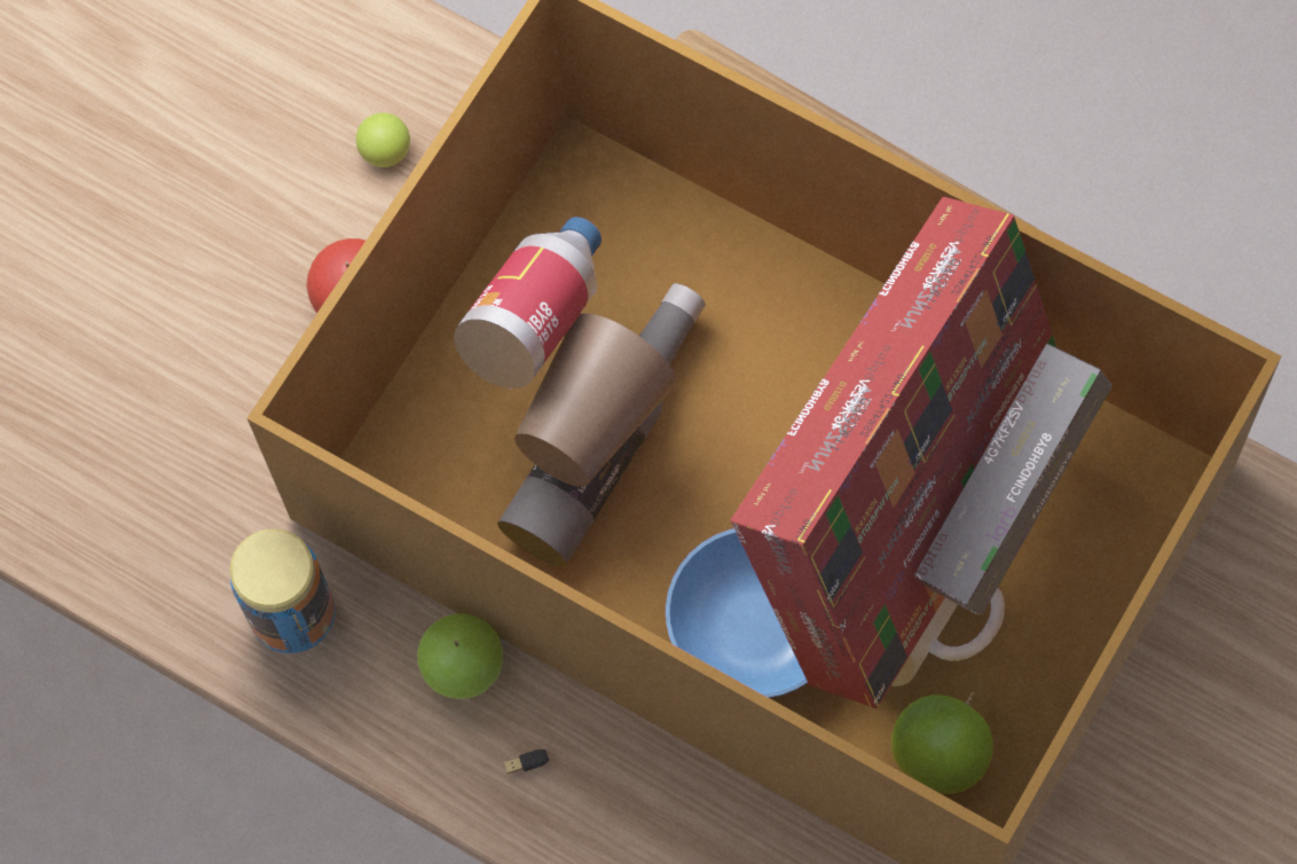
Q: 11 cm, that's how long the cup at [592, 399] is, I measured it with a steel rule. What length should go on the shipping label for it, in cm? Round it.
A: 11 cm.
